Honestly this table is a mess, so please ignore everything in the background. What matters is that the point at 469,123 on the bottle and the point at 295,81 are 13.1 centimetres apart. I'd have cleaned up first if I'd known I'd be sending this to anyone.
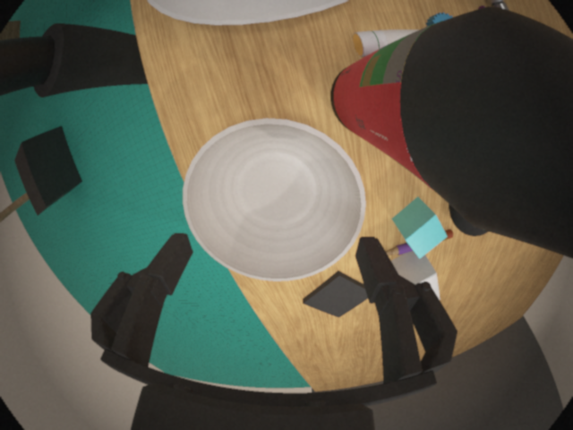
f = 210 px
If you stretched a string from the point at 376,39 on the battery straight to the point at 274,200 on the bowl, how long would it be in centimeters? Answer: 14.1 centimetres
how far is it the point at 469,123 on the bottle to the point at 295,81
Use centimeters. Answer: 13.1 centimetres
